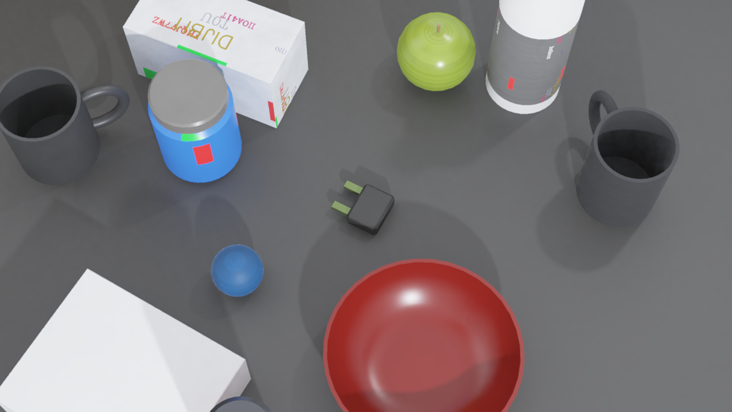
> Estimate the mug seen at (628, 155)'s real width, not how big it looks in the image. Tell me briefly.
66 mm
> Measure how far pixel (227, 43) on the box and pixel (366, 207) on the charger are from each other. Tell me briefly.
Estimated: 182 mm.
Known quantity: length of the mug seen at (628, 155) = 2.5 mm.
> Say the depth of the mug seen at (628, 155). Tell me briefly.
Around 1025 mm.
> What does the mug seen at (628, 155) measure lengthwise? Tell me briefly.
It looks closer to 105 mm, so I'd double-check that 2.5 mm.
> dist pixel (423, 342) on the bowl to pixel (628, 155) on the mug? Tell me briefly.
About 248 mm.
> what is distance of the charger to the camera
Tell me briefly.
It's 998 mm away.
